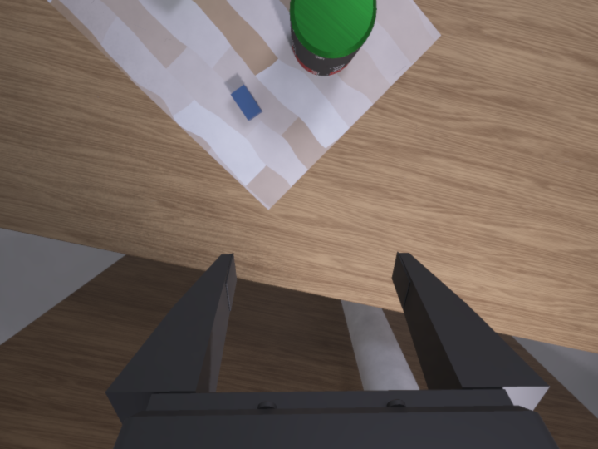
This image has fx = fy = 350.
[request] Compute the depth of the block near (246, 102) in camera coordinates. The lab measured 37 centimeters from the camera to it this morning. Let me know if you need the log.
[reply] 37 centimeters
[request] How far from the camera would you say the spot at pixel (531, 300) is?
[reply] 44.9 centimeters
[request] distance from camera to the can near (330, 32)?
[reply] 27.4 centimeters
